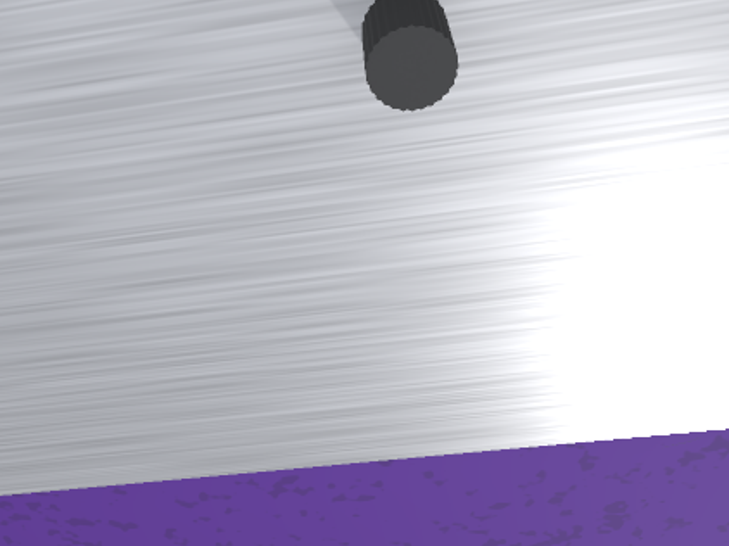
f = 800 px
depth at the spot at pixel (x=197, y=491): 0.27 meters
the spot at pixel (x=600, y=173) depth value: 0.19 meters
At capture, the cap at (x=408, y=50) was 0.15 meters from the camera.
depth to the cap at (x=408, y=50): 0.15 meters
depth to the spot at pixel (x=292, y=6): 0.162 meters
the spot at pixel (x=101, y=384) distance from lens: 0.234 meters
